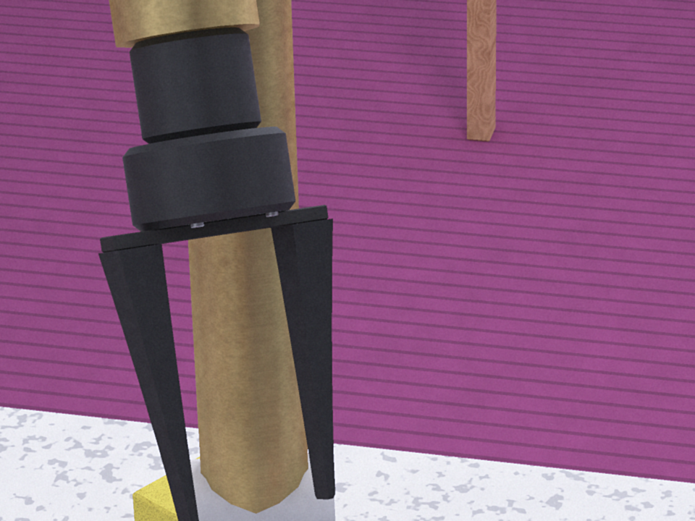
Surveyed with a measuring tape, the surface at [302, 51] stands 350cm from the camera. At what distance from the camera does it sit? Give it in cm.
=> 350cm
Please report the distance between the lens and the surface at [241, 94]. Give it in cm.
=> 75.5cm
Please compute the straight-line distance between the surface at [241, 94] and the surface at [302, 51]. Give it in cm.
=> 275.6cm
